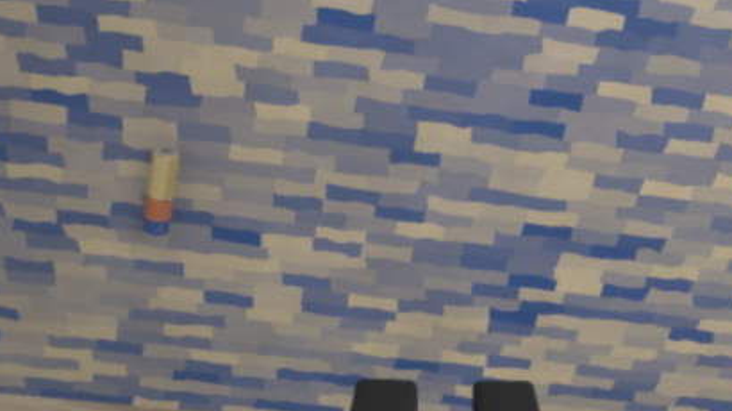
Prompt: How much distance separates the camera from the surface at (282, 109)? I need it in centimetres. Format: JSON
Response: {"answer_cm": 38.5}

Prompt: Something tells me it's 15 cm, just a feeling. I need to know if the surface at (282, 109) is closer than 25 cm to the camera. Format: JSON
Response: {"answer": false}

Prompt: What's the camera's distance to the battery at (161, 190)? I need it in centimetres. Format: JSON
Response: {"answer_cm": 39.5}

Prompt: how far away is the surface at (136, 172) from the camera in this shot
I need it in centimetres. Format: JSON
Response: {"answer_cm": 40.7}

